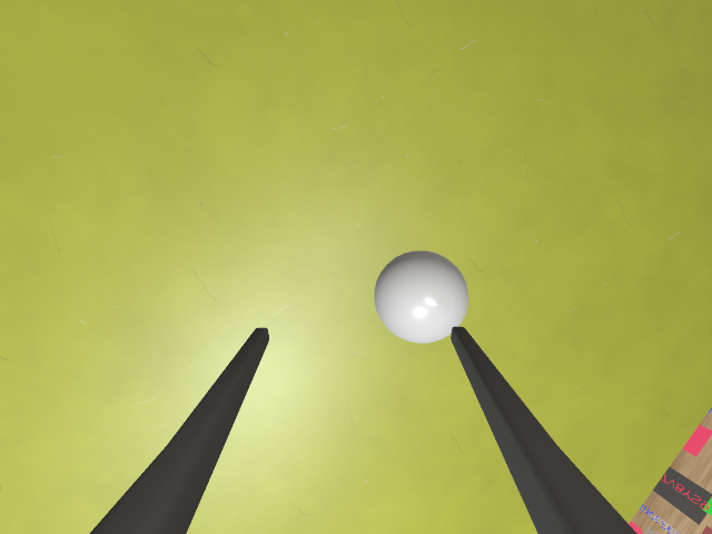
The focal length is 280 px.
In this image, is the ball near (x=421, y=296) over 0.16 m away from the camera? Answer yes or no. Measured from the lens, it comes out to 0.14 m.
no
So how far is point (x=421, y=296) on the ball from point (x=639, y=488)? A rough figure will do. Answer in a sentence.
It comes to 0.29 m.
